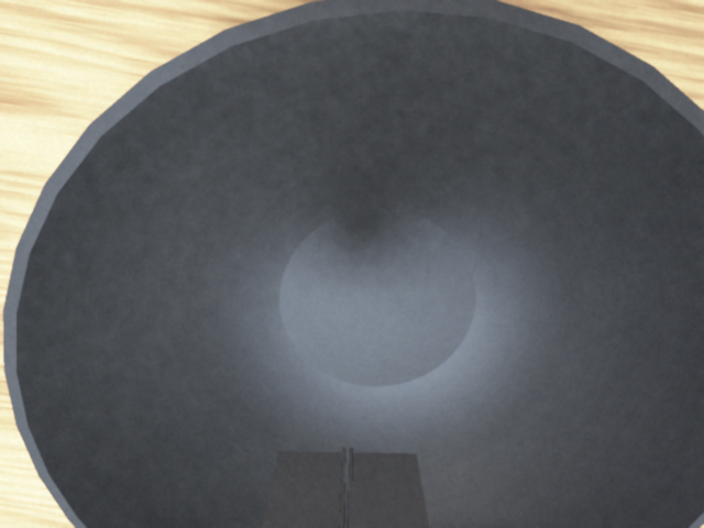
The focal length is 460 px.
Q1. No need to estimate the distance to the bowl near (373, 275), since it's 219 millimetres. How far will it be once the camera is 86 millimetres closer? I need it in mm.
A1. That would be 133 millimetres.

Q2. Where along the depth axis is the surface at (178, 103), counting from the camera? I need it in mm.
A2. Relative to the camera, the surface at (178, 103) sits at a depth of 127 millimetres.

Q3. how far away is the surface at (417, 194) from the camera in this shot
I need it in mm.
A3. Along the camera's viewing axis, the surface at (417, 194) is 203 millimetres out.

